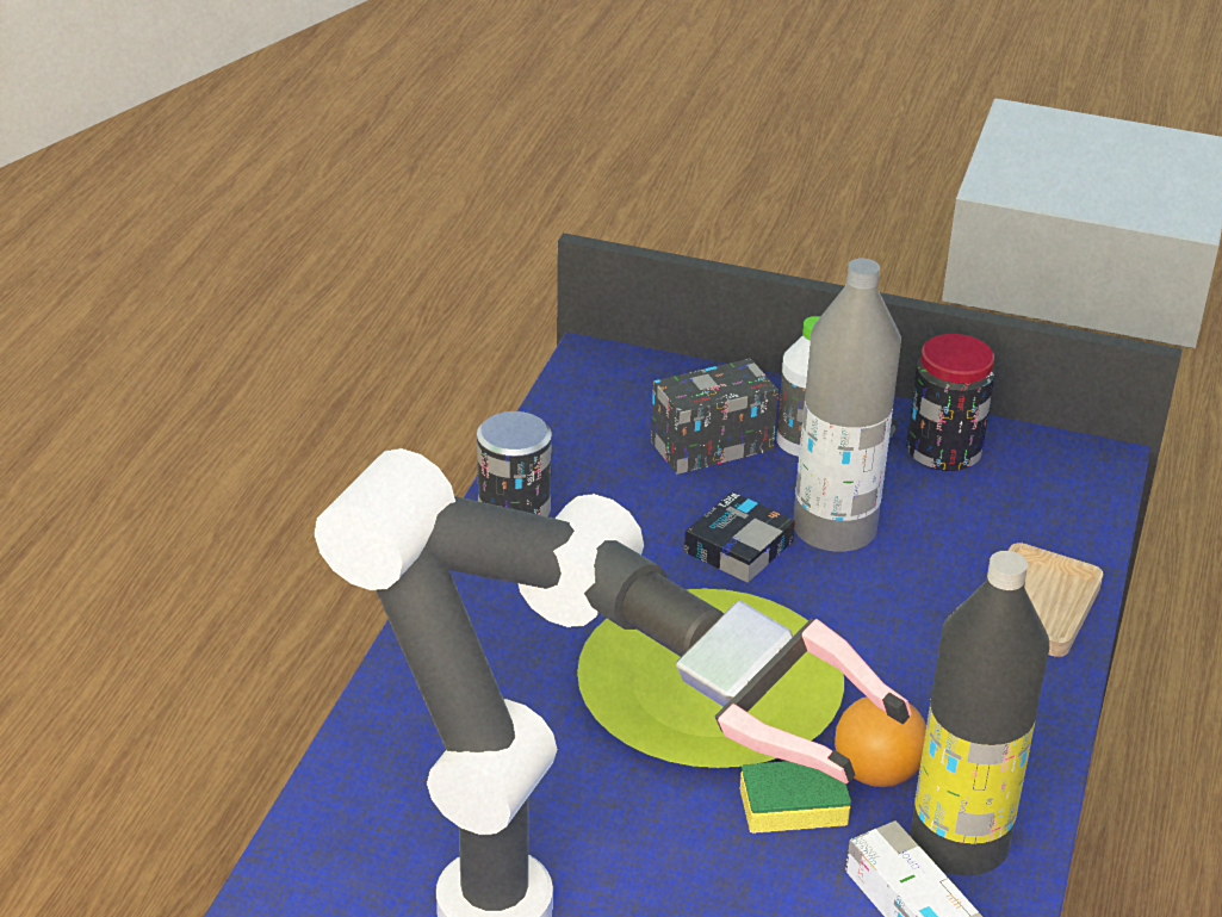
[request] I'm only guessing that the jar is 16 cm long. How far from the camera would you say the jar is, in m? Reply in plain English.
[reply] The scene depth at the jar is 2.24 m.
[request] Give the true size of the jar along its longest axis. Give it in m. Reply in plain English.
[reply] The overall length of the jar works out to 0.15 m.
